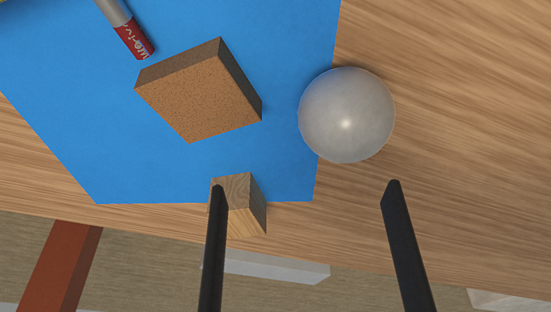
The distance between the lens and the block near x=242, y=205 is 324 mm.
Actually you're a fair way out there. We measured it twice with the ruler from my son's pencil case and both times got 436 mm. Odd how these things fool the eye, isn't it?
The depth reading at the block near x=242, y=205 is 436 mm.
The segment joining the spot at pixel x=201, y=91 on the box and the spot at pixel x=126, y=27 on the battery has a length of 79 mm.
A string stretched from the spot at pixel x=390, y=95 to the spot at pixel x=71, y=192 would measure 469 mm.
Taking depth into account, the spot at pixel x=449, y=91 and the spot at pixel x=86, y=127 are 407 mm apart.
